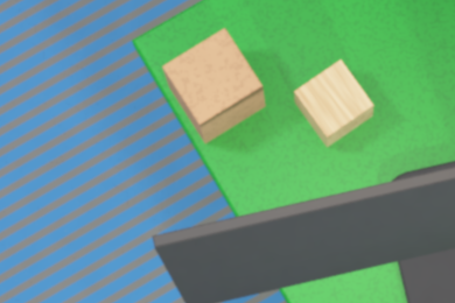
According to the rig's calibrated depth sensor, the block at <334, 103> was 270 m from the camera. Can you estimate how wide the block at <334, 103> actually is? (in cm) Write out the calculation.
270 m can't be right, so I'll go by the picture.
Distance from the camera ≈ 186.4 cm
Edges: (308, 121), (358, 86)
Span in the image = √((358 − 308)² + (121 − 86)²) = 61 px
Focal length ≈ 2210 px
Physical span = distance from the camera × span in the image / focal length = 186.4 × 61 / 2210 = 5.1 cm
